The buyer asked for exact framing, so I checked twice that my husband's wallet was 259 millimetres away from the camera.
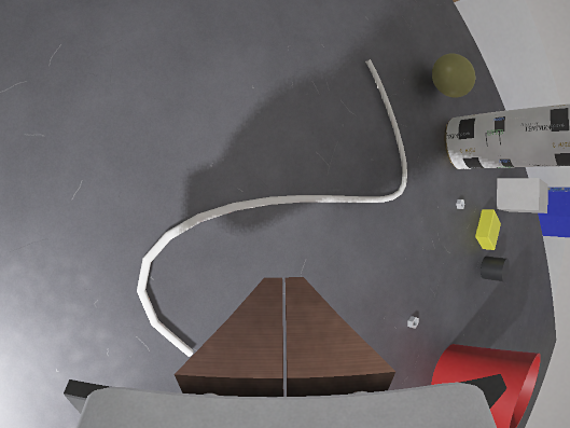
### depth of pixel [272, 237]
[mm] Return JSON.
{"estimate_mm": 193}

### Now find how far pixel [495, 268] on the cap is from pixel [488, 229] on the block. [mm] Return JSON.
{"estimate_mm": 53}

